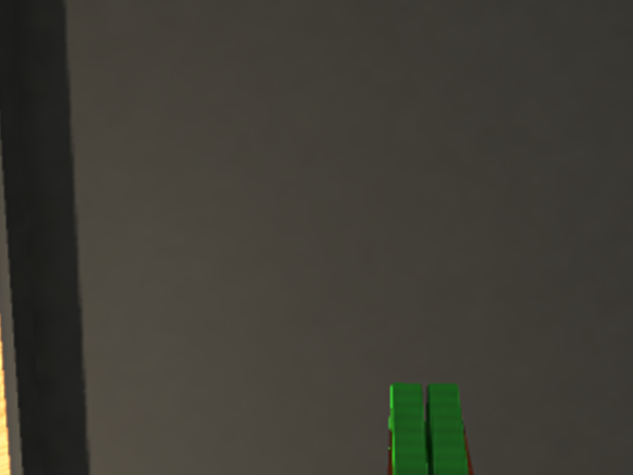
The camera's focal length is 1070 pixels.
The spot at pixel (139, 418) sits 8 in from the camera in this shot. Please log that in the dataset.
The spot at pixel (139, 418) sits 8 in from the camera.
